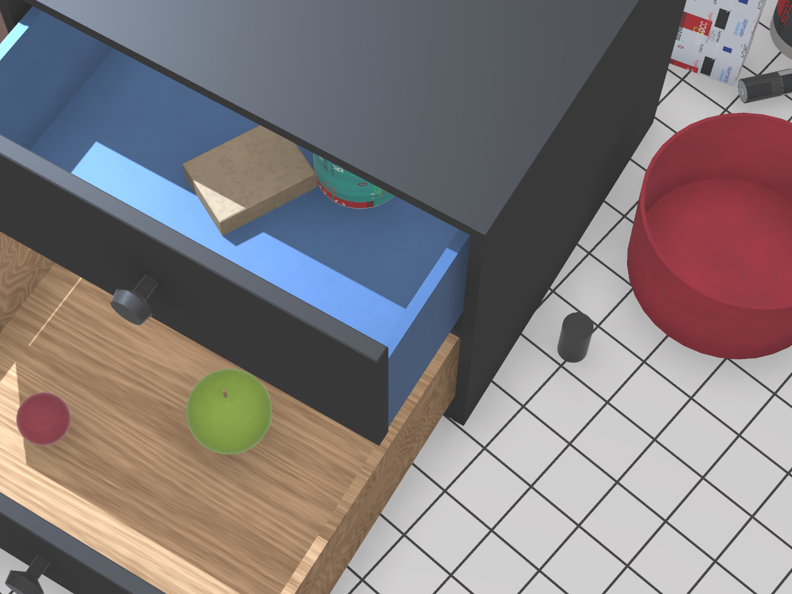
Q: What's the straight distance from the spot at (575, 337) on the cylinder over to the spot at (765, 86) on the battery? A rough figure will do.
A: Looks like 0.3 metres.
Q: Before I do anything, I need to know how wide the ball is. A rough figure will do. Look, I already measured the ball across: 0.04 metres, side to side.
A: You said it's 0.04 metres.
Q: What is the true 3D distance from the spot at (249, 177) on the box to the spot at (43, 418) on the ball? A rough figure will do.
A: Straight line: 0.25 metres.
